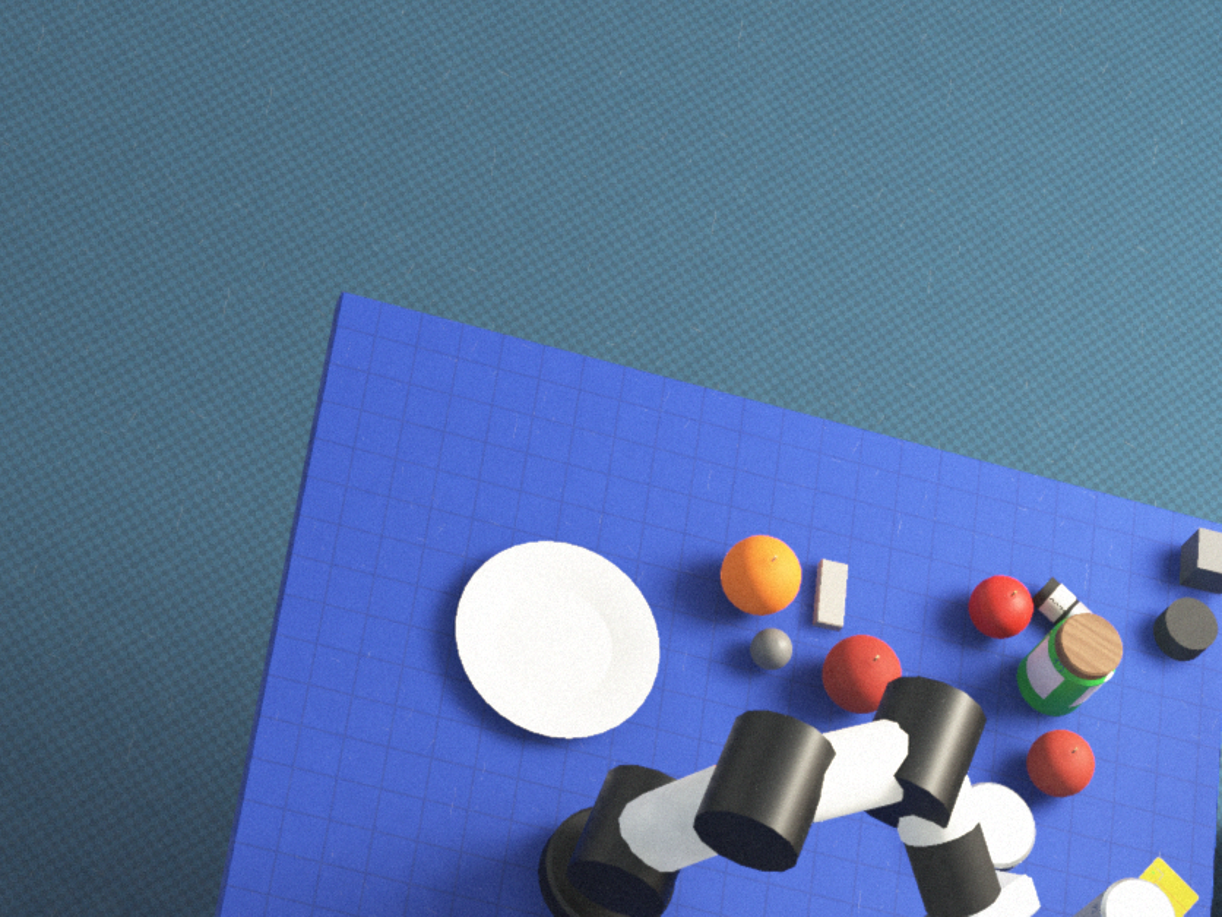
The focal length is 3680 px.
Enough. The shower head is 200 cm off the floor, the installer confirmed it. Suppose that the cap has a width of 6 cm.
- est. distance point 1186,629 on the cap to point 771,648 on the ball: 42 cm.
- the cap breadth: 6 cm.
